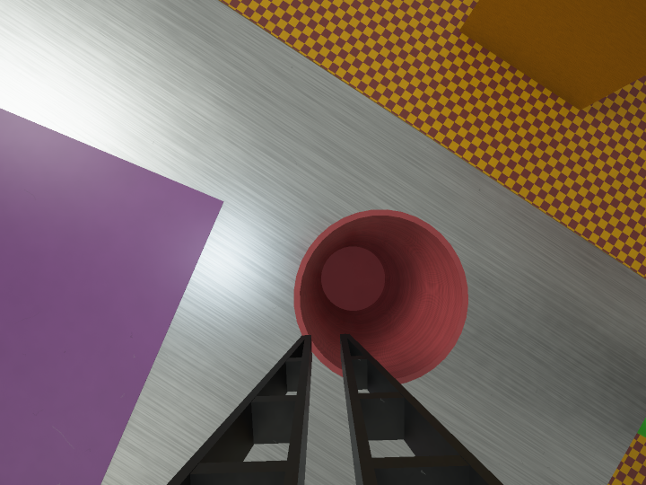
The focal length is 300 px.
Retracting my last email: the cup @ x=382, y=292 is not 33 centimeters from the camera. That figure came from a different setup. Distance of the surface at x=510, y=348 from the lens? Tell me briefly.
About 26.5 centimeters.

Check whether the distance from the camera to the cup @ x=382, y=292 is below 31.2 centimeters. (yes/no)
yes

